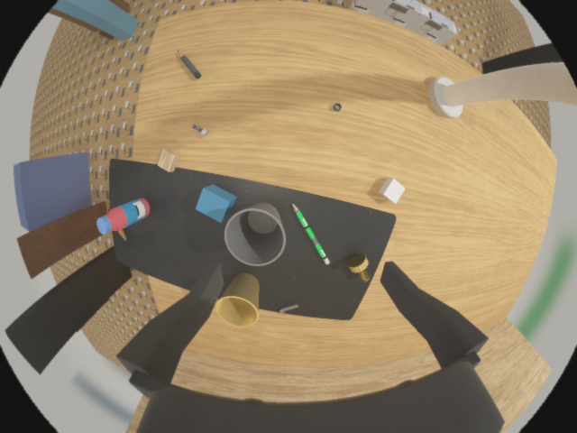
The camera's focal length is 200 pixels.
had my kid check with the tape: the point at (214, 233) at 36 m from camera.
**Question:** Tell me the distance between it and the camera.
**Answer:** That 36 m doesn't fit this picture. I'd estimate 35.7 cm.

